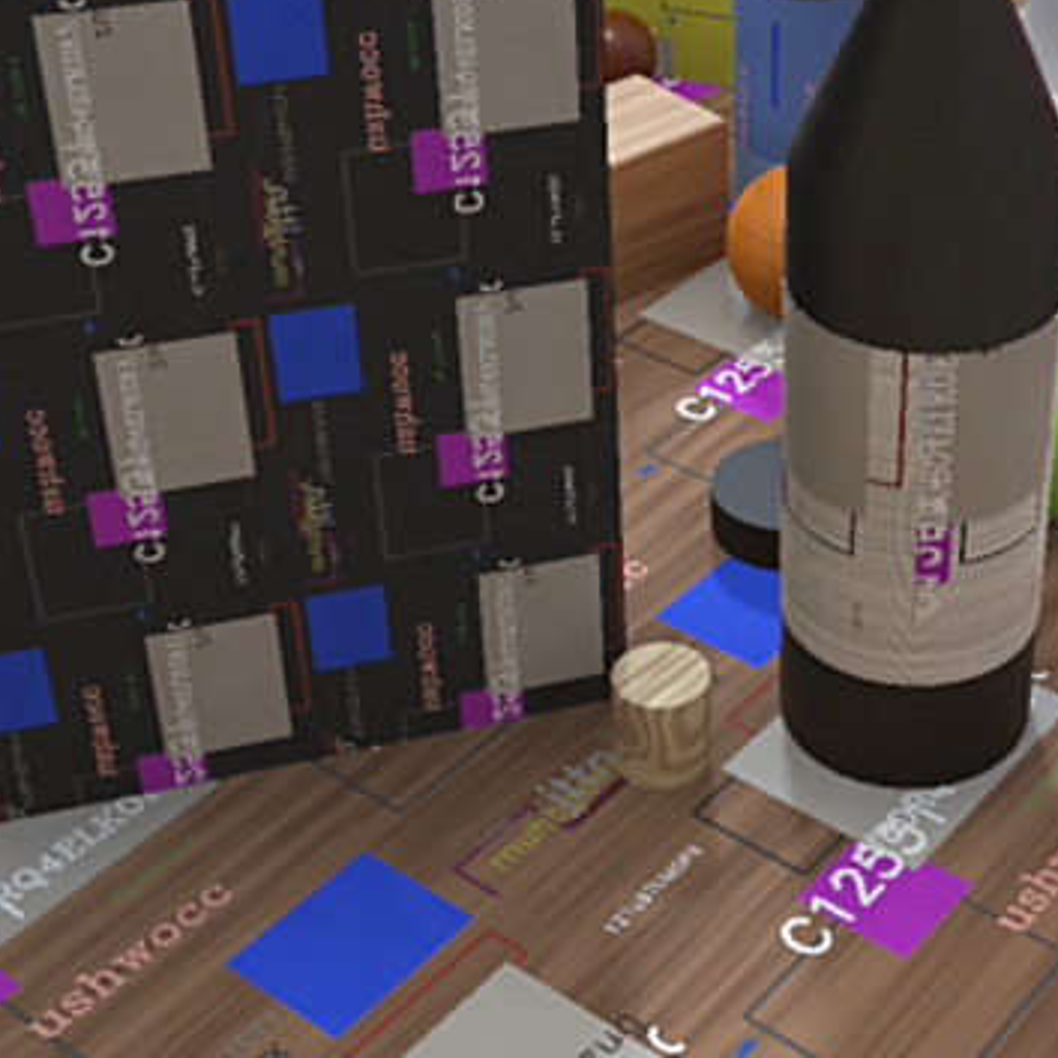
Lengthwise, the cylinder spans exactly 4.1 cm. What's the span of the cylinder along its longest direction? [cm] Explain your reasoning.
Actual size ≈ 4.1 cm (given)
No estimate is needed, so the answer is 4.1 cm.
